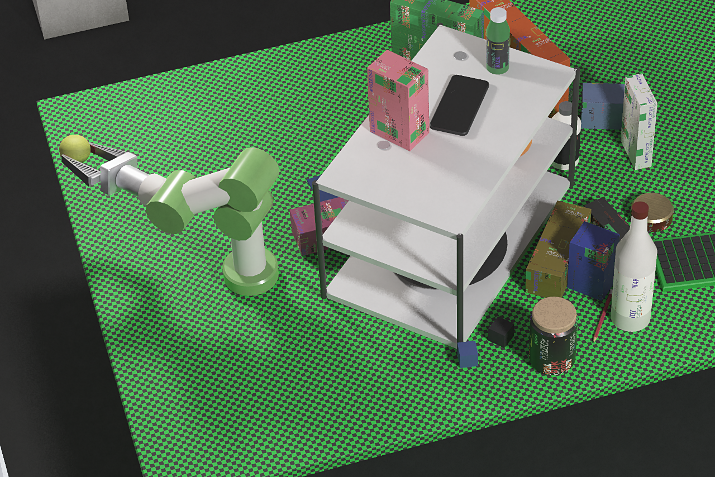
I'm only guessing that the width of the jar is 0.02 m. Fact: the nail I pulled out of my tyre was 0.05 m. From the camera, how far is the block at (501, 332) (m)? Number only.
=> 3.82
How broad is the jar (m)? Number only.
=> 0.09
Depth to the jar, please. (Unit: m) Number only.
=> 3.7
